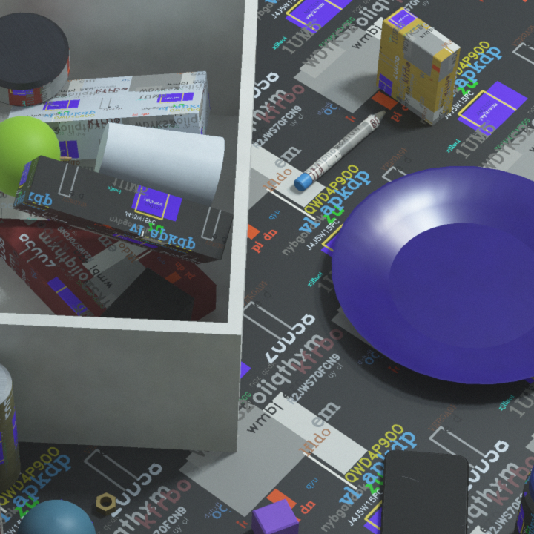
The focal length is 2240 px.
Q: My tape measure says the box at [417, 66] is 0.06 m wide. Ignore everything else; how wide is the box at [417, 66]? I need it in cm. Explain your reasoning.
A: Physical size = 6.0 cm (from the question)
No estimate is needed, so the answer is 6.0 cm.
